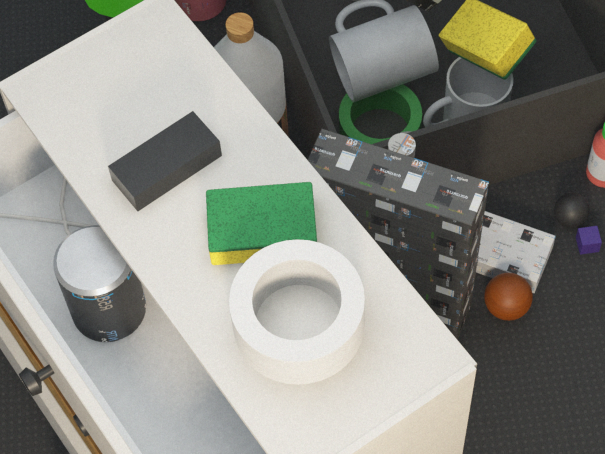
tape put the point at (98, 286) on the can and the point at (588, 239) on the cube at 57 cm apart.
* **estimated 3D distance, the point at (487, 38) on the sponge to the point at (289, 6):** 27 cm
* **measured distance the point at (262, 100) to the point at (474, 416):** 36 cm
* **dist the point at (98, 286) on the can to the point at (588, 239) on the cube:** 57 cm
